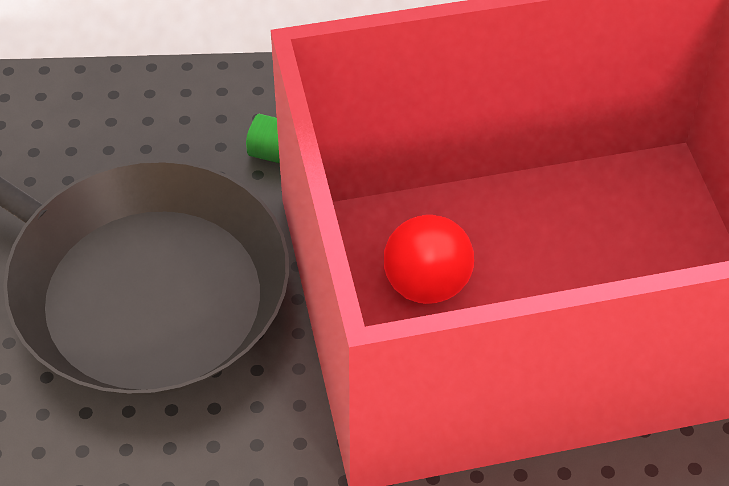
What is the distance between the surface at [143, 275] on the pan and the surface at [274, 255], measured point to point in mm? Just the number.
120

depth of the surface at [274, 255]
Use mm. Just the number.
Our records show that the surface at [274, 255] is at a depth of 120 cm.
1200

